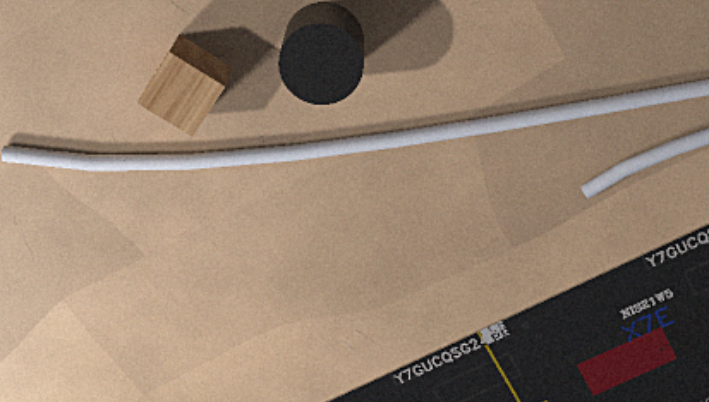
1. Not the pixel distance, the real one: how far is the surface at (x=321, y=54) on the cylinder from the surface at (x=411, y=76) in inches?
1.9
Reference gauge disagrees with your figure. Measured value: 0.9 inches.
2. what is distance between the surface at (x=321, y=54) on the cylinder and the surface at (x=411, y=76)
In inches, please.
0.9
